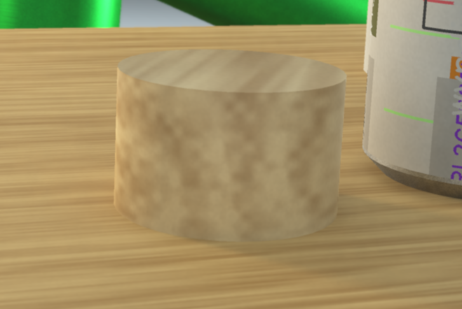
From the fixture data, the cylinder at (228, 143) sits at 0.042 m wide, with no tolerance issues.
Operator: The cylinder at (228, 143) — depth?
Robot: 0.208 m
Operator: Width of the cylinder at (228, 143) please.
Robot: 0.042 m
